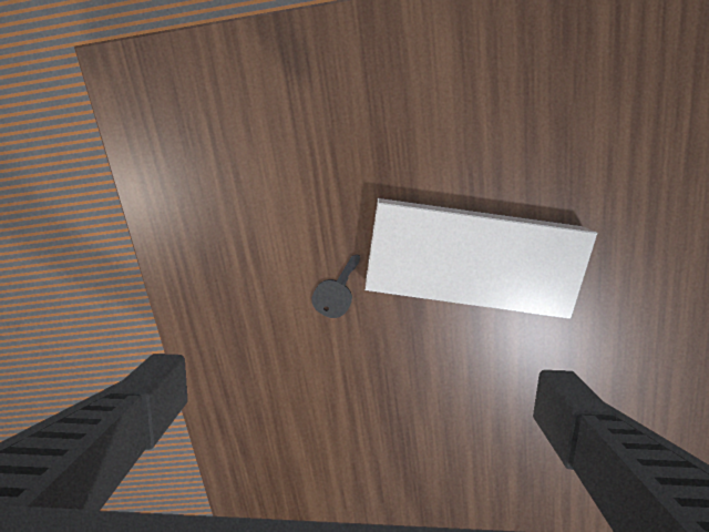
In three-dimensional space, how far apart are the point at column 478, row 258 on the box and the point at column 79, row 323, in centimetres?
124.4 cm
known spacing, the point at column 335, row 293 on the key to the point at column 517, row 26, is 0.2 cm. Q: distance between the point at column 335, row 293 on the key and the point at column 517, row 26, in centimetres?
About 20.2 cm, going by the photo. Is 0.2 cm a typo?
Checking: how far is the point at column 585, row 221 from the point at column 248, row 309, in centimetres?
24.2 cm
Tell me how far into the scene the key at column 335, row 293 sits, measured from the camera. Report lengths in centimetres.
30 cm
